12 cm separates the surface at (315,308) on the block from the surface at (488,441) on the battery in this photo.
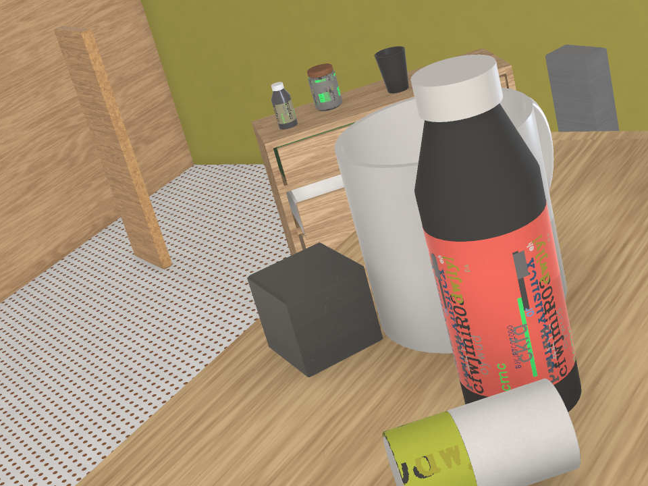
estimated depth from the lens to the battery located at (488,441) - 35 cm
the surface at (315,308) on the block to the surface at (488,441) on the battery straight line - 12 cm
